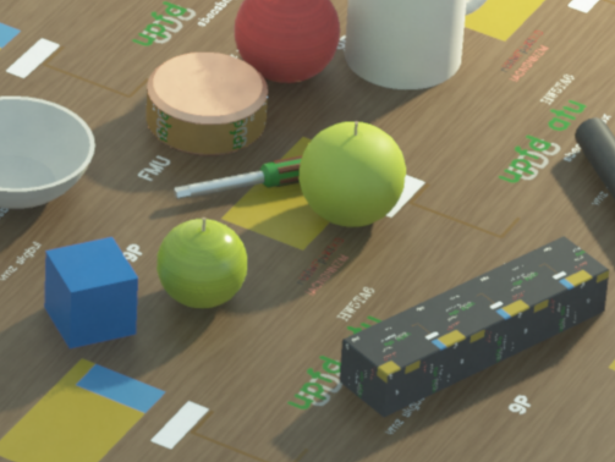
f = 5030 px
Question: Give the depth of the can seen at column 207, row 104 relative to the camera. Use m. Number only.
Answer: 3.53

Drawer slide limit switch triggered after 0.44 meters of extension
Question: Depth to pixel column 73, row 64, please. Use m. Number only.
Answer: 3.62

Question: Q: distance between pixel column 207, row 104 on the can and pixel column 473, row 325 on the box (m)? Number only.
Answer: 0.3

